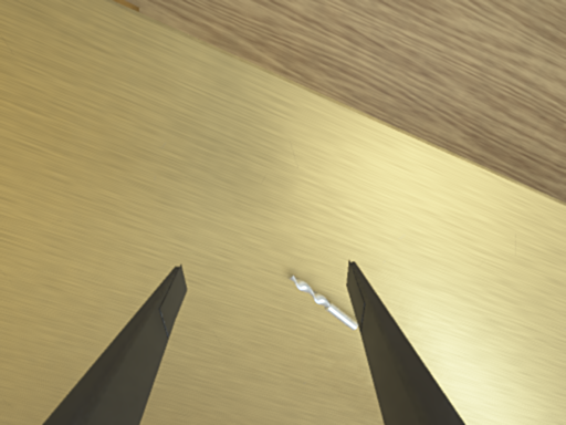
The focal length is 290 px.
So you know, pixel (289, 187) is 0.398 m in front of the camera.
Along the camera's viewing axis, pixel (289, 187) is 0.398 m out.
